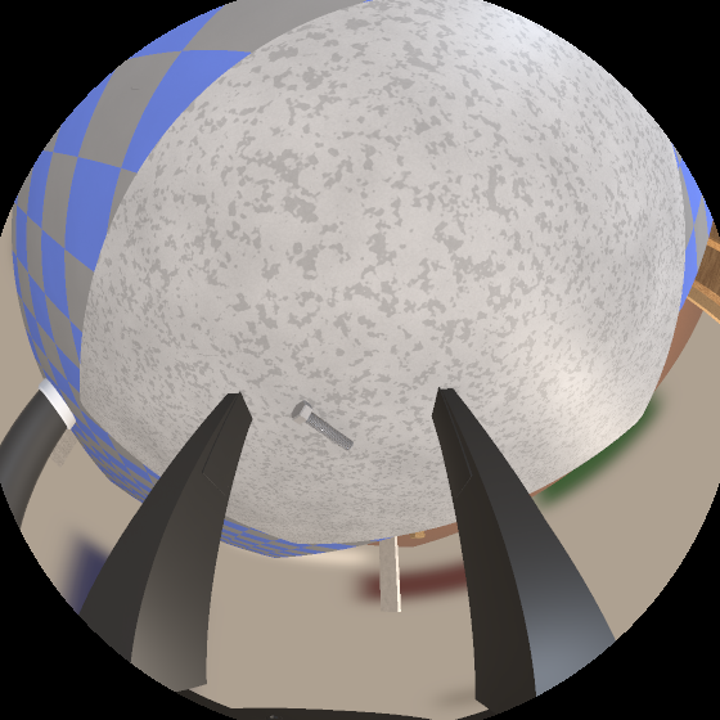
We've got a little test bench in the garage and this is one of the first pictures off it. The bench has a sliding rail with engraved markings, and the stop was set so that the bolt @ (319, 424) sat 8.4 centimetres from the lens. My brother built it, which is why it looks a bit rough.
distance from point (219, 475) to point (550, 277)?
~11.5 centimetres
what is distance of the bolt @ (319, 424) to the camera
8.4 centimetres
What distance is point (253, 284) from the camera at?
~5.9 centimetres
